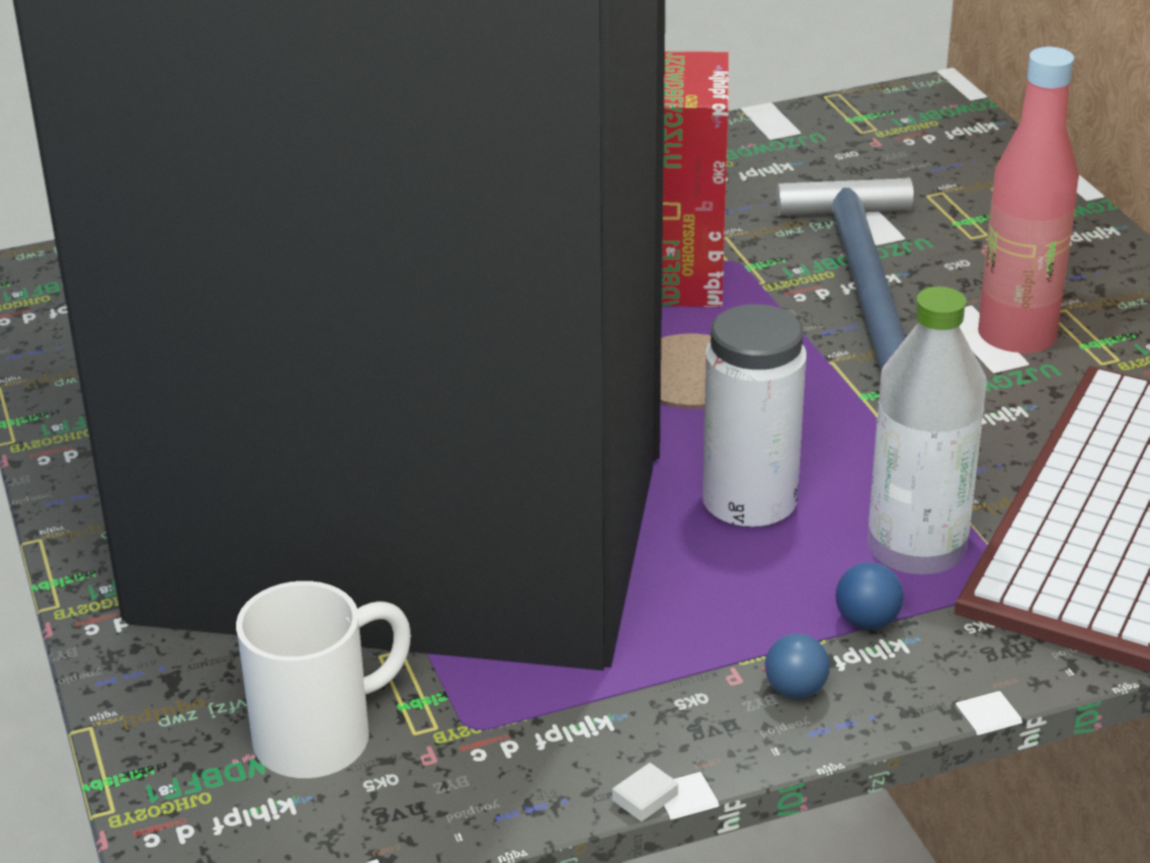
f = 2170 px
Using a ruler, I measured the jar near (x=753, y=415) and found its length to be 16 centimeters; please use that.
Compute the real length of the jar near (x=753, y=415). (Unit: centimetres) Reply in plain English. 16 centimeters.
